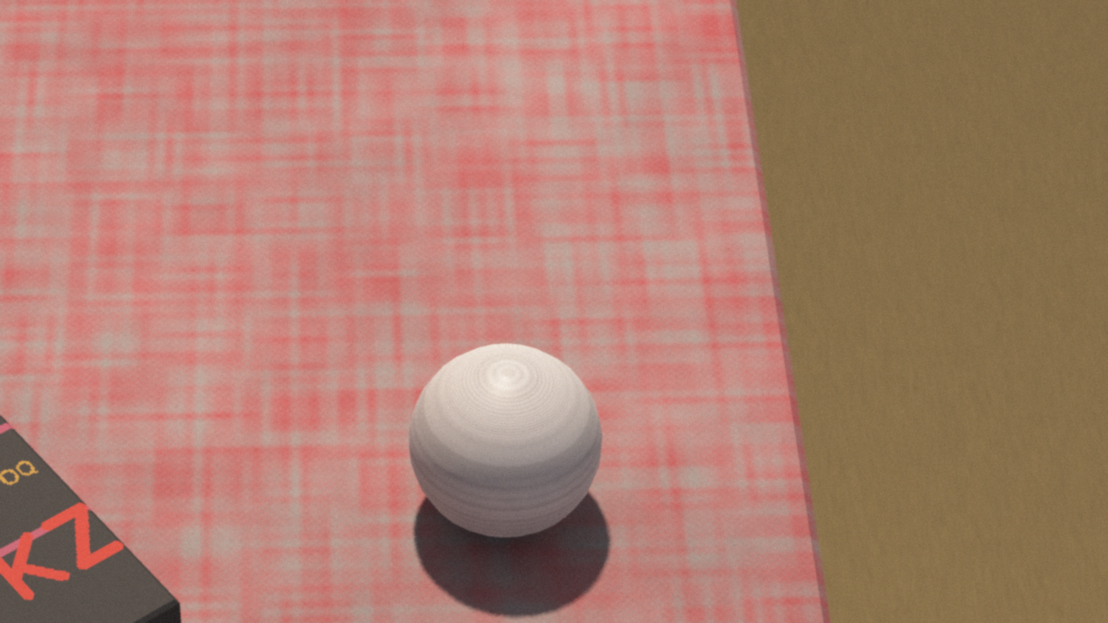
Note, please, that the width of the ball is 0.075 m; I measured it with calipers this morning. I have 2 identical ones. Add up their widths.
That would be 0.15 m.
